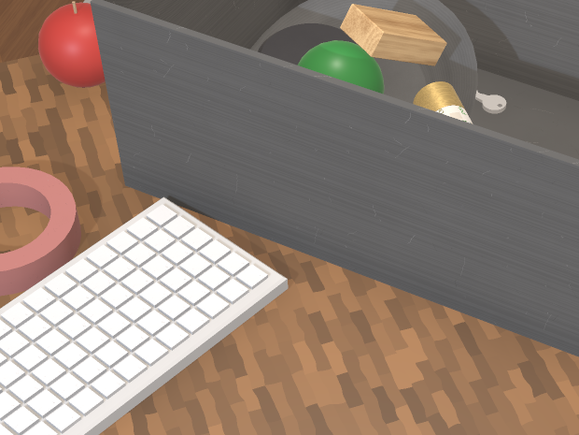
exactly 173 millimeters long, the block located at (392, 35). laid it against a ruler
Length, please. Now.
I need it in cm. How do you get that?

True size = 17.3 cm (given)
So the length is 17.3 cm.
